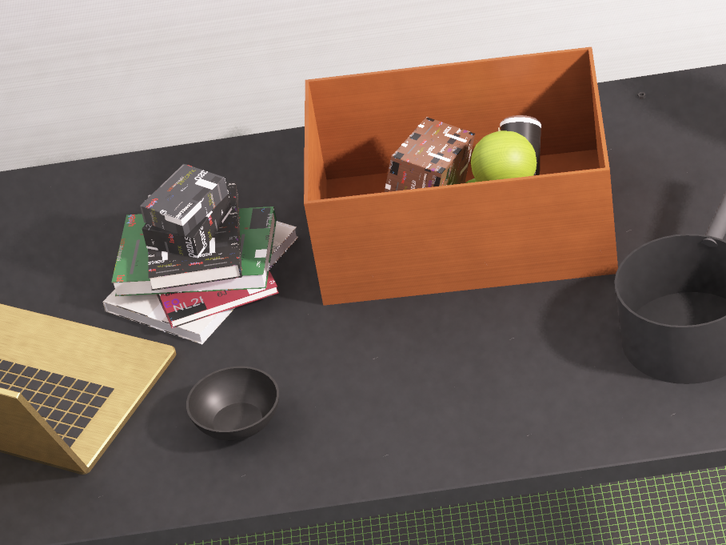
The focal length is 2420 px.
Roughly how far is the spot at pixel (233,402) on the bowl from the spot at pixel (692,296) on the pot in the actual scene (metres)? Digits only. 0.59
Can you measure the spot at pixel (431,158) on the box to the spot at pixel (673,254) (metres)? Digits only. 0.33
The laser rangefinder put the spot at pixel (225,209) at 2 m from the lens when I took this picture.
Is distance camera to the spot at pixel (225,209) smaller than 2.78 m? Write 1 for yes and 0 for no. 1
